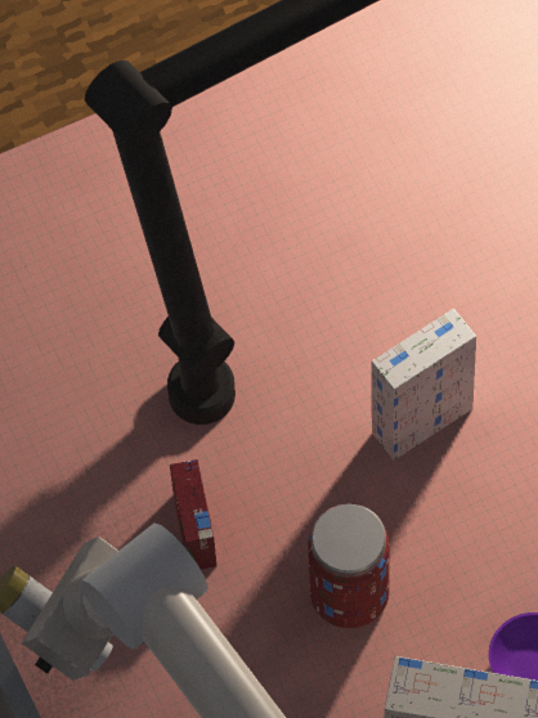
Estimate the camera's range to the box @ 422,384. ~380 cm.
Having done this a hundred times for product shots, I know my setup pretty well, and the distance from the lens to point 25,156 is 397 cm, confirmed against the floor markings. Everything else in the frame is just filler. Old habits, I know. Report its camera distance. 397 cm.
